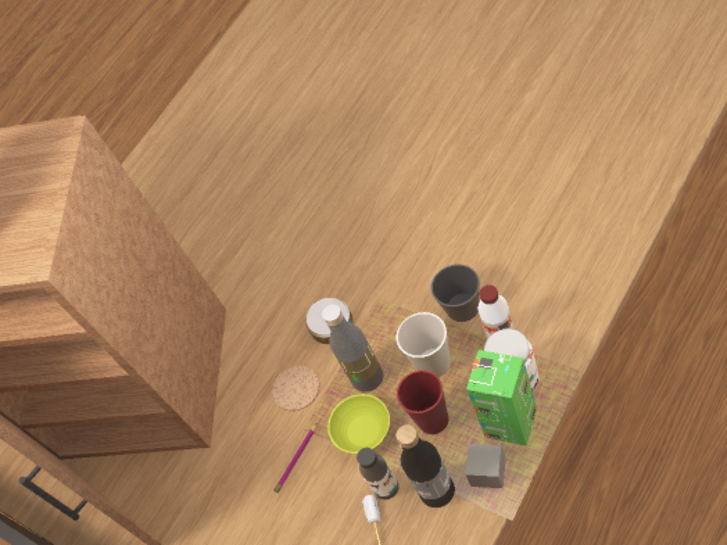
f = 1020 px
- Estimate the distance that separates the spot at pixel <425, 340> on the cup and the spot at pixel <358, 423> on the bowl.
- 0.19m.
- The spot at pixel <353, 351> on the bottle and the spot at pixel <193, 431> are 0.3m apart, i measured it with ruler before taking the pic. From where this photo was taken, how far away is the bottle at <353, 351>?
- 1.56m.
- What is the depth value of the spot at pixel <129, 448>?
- 1.71m.
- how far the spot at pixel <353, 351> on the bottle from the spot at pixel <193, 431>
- 0.3m.
